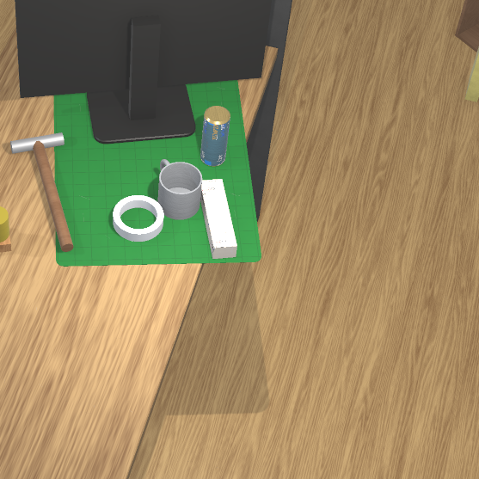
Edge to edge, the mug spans 0.3 feet.
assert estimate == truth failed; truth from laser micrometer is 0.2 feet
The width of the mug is 0.2 feet.
